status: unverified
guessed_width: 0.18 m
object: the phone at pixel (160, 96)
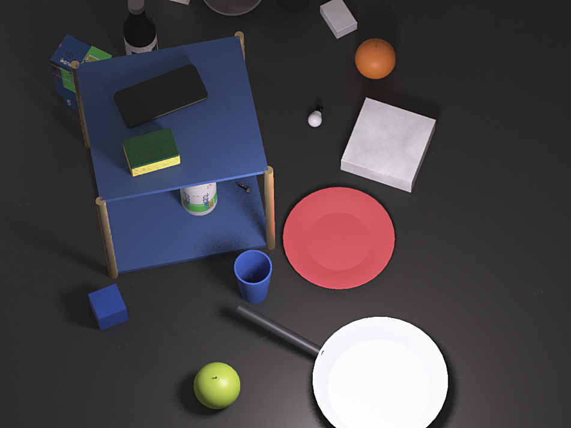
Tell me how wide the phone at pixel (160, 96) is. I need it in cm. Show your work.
Distance ≈ 429.4 cm
Opposite edges: (153, 77), (167, 114)
Size in pixels = √((167 - 153)² + (114 - 77)²) = 40 px
Focal length ≈ 2470 px
True size = distance · size in pixels / focal length = 429.4 · 40 / 2470 = 7.0 cm
